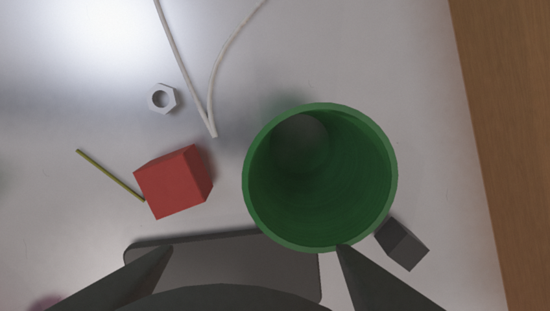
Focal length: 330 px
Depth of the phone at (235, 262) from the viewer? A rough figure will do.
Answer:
Estimated at 0.26 m.
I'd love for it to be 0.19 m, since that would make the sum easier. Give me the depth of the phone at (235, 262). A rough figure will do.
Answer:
Depth: 0.26 m.
